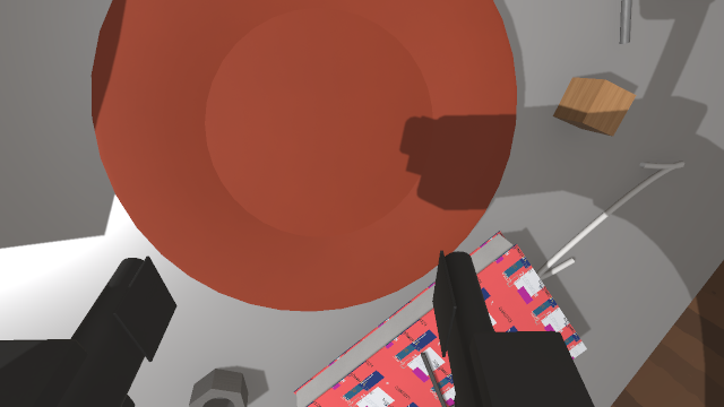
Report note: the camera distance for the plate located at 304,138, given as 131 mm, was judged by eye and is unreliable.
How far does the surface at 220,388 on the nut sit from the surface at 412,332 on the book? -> Roughly 155 mm.
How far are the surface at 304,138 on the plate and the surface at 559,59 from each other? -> Roughly 190 mm.
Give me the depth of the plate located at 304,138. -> Roughly 246 mm.
